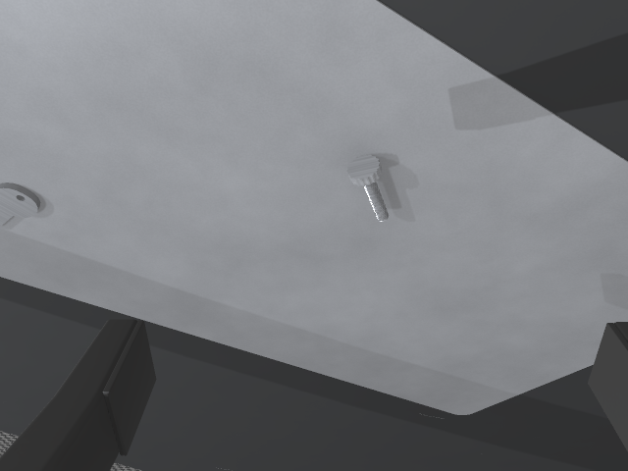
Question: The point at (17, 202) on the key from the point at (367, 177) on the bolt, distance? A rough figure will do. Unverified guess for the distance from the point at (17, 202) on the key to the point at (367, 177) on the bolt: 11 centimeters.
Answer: Approx. 17 centimeters

